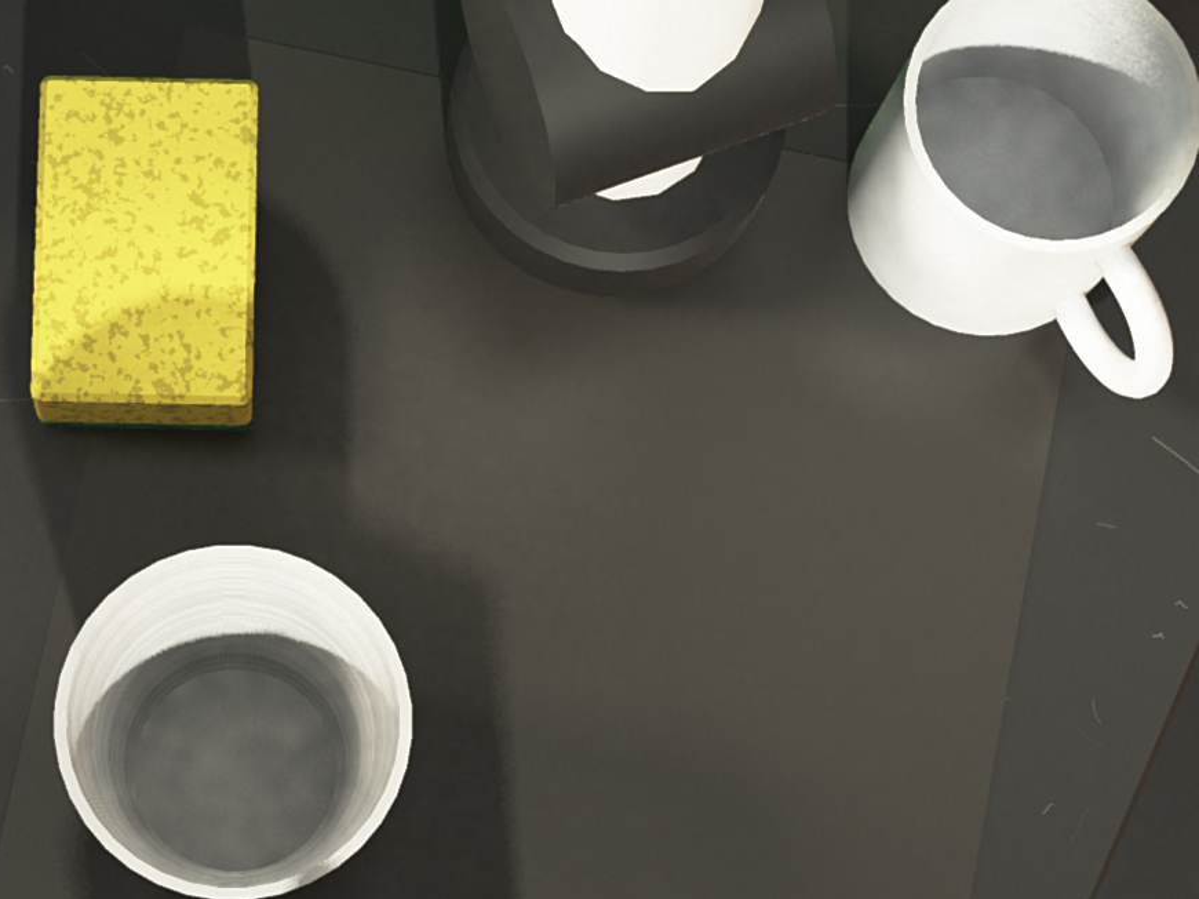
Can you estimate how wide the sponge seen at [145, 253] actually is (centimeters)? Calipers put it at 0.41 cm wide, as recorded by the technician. 0.41 cm can't be right. It looks like about 6.1 cm.
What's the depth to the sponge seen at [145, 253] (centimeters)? around 94.3 cm
